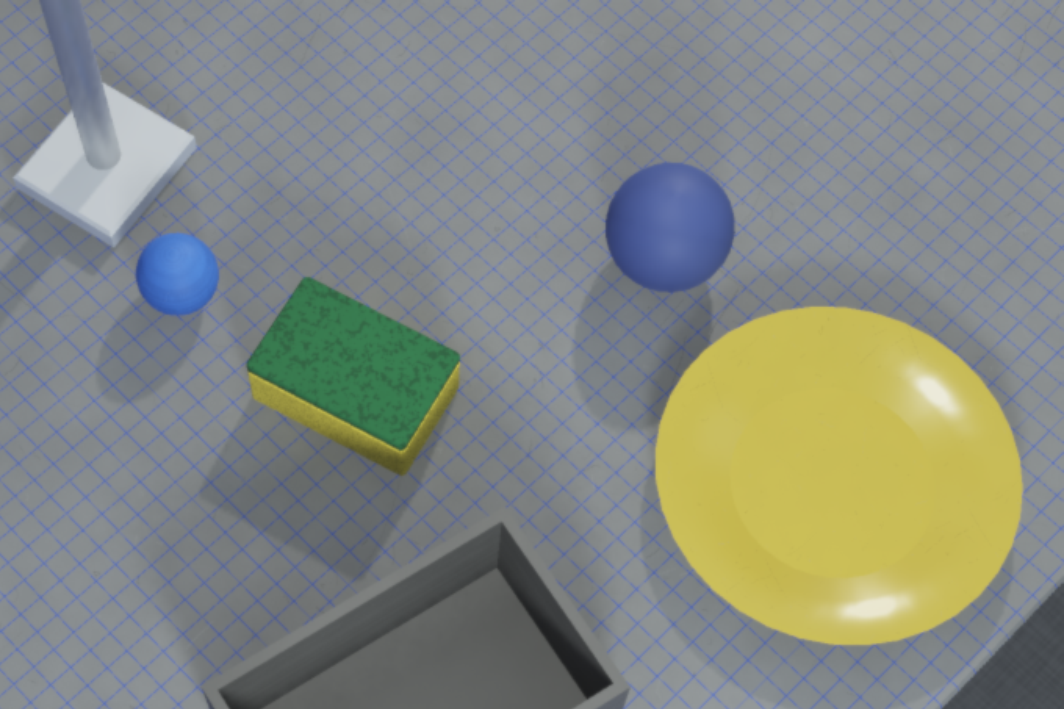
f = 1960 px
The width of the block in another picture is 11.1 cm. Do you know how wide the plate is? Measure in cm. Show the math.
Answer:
Distance from the camera ≈ 97.6 cm
Edges: (656, 475), (1020, 475)
Size in pixels = 1020 - 656 = 364 px
Physical size = distance from the camera × size in pixels / focal length = 97.6 × 364 / 1960 = 18.1 cm
